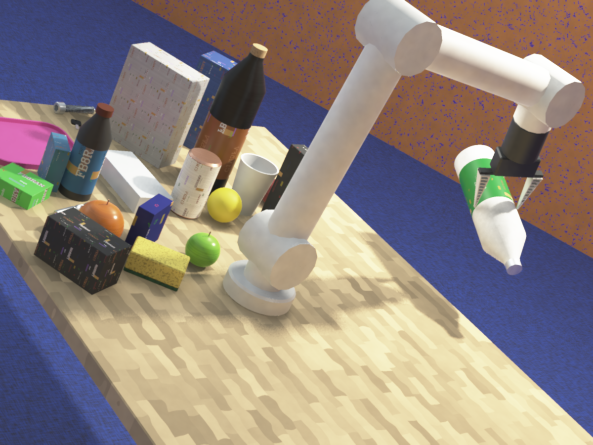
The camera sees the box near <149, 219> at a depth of 6.3 ft.
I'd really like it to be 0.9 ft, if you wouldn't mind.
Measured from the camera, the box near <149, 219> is 6.3 ft away.
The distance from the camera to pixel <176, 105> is 7.3 ft.
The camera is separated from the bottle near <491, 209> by 7.3 ft.
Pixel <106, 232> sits 5.9 ft from the camera.
